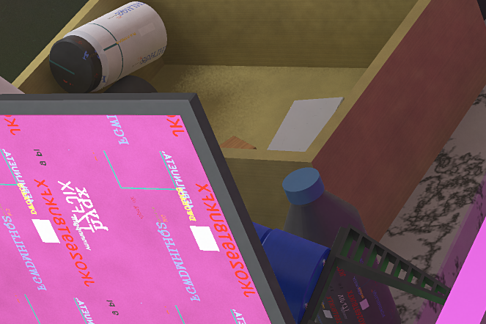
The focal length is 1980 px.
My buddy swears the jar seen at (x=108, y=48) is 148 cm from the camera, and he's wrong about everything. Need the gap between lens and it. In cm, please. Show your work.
Physical span: about 6.1 cm
Opposite edges: (93, 20), (121, 77)
Apparent span = sqrt((121 - 93)^2 + (77 - 20)^2) = 64 px
Depth = focal length * physical span / apparent span = 1980 * 6.1 / 64 = 188.7 cm
